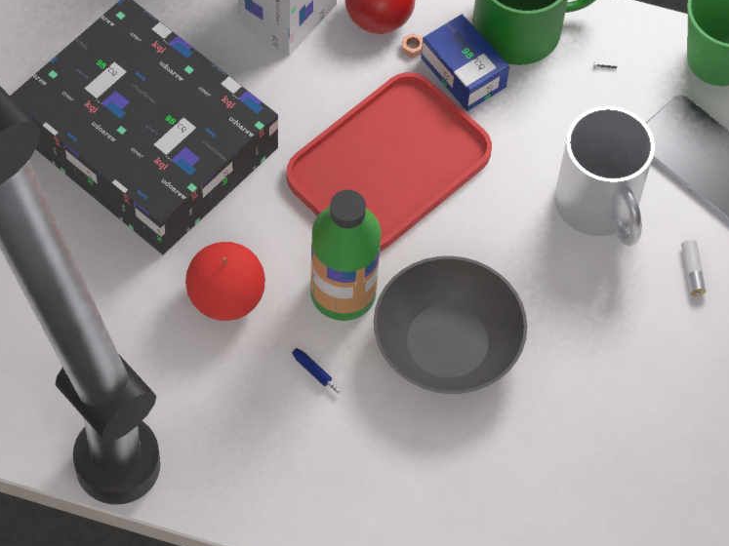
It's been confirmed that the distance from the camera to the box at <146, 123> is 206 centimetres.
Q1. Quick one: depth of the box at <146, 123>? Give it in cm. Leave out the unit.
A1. 206

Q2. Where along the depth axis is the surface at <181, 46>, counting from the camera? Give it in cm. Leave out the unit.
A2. 210

